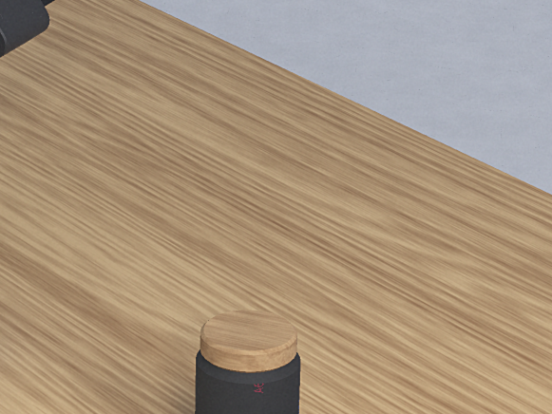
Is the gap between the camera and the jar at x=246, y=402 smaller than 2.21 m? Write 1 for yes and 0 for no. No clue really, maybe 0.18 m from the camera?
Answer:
1
